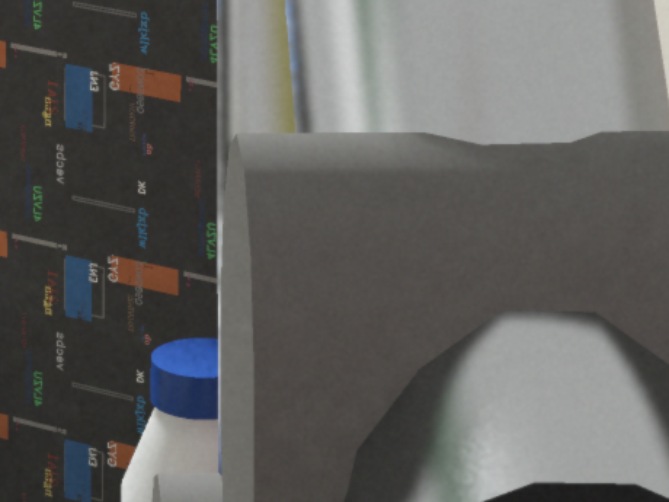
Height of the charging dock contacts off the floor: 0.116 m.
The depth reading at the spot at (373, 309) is 0.556 m.
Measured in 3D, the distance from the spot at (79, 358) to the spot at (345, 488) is 0.581 m.
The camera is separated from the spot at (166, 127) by 1.089 m.
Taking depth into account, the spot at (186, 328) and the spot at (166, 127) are 0.062 m apart.
